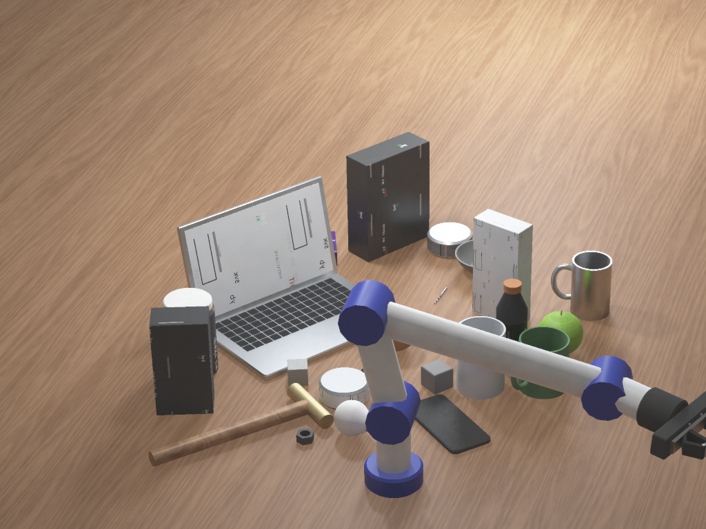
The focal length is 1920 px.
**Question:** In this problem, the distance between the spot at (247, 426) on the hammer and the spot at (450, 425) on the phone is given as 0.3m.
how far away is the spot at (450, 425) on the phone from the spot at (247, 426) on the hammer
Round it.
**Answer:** 0.3m

